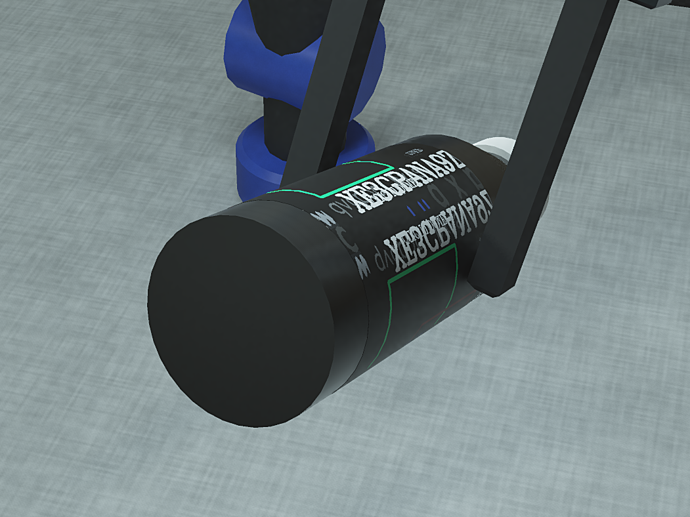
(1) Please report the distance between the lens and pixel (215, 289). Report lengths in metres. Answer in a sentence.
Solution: The range from the camera to pixel (215, 289) is 0.301 metres.
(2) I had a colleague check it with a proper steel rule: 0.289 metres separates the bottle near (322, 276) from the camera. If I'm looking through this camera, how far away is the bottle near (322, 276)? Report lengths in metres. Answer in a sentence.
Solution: The camera sees the bottle near (322, 276) at a depth of 0.289 metres.
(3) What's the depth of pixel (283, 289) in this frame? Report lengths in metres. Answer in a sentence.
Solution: Relative to the camera, pixel (283, 289) sits at a depth of 0.292 metres.
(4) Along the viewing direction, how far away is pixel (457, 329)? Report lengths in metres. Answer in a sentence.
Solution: Along the camera's viewing axis, pixel (457, 329) is 0.754 metres out.
